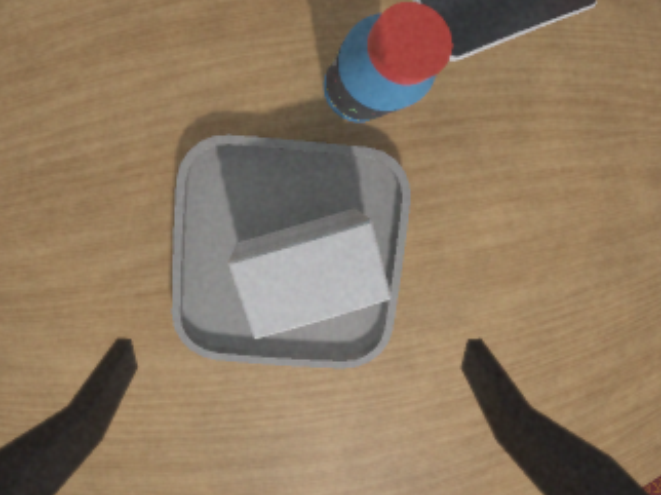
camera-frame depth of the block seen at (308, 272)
Approximately 213mm.

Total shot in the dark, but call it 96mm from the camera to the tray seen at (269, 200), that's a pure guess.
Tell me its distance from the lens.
254mm from the camera.

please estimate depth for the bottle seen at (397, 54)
The camera is 140mm from the bottle seen at (397, 54).

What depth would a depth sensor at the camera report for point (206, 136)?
Maybe 244mm.

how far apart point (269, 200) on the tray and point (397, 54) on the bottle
My estimate is 135mm.

